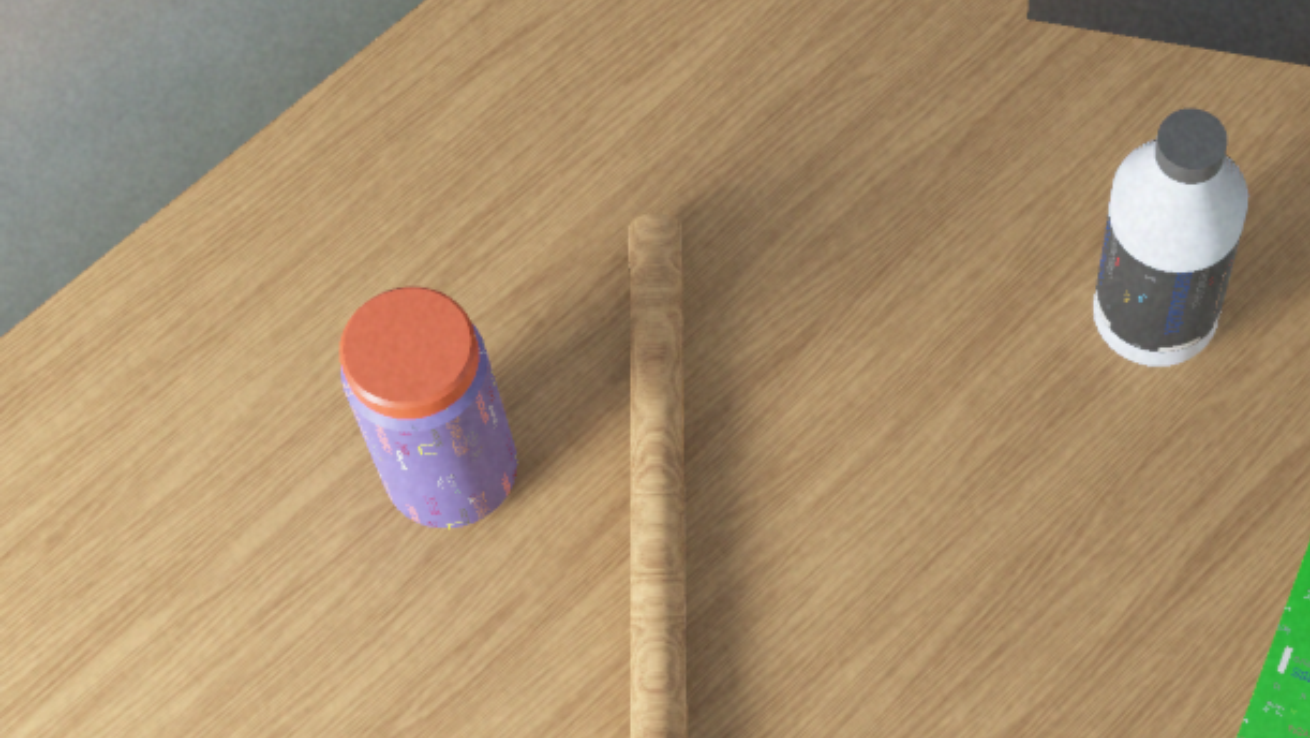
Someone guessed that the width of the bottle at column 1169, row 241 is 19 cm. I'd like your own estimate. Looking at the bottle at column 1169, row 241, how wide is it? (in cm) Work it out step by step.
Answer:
Distance: about 119.1 cm
Endpoints: (1106, 220), (1235, 253)
Apparent size = sqrt((1235 - 1106)^2 + (253 - 220)^2) = 133 px
Focal length: about 2700 px
Physical size = distance * apparent size / focal length = 119.1 * 133 / 2700 = 5.9 cm
